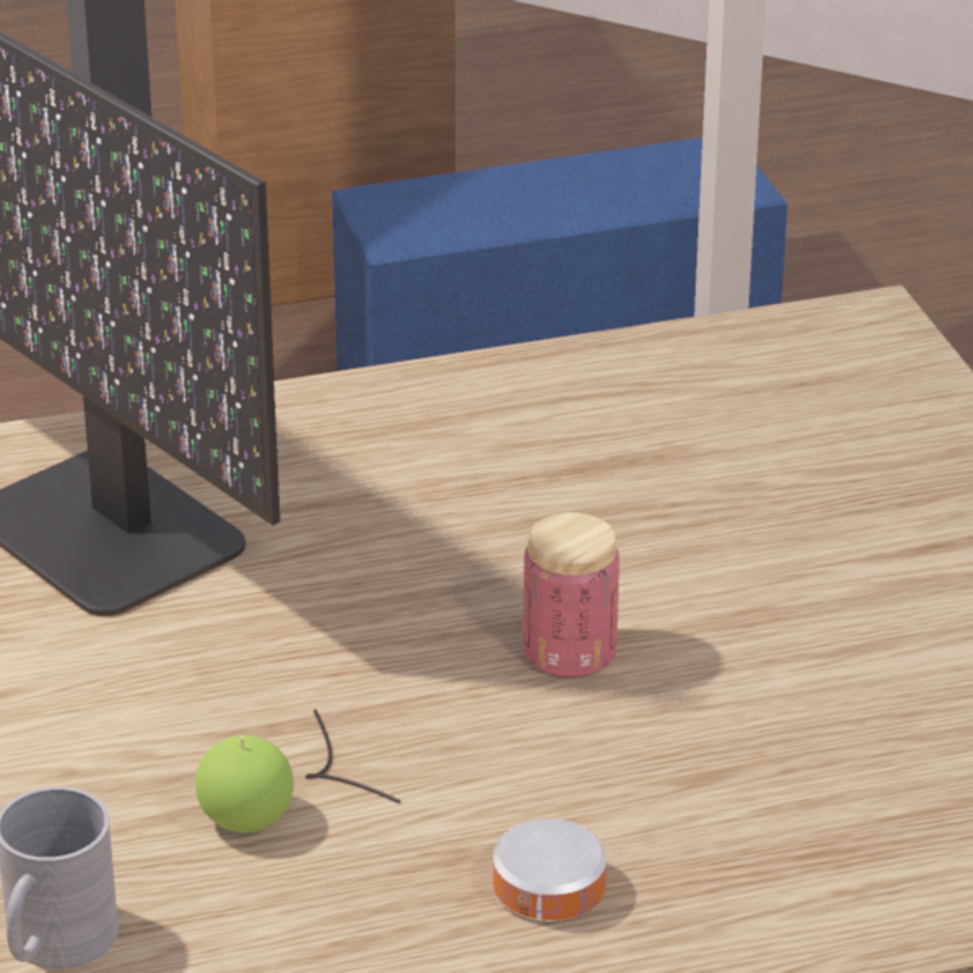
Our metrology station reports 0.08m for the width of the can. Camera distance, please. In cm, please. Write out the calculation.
Real span = 8.0 cm (given)
Endpoints: (493, 870), (606, 870)
Span in the image = 606 − 493 = 113 px
Focal length ≈ 3070 px
Depth = focal length × real span ÷ span in the image = 3070 × 8.0 ÷ 113 = 217.3 cm
